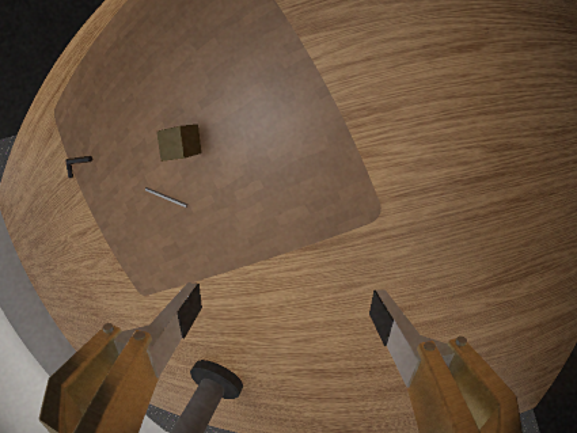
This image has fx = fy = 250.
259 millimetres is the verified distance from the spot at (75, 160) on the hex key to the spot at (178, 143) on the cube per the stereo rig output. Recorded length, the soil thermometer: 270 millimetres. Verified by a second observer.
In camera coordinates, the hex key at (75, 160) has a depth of 305 millimetres.
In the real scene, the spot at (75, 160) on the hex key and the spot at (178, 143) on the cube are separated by 259 millimetres, point to point.
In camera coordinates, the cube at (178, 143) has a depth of 221 millimetres.
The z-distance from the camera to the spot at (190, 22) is 201 millimetres.
